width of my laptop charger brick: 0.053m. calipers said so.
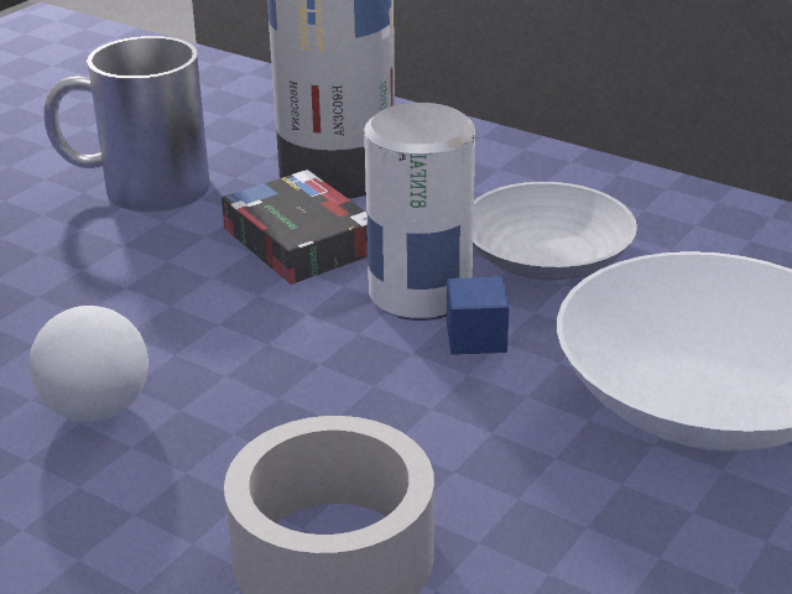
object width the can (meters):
0.064
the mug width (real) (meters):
0.112
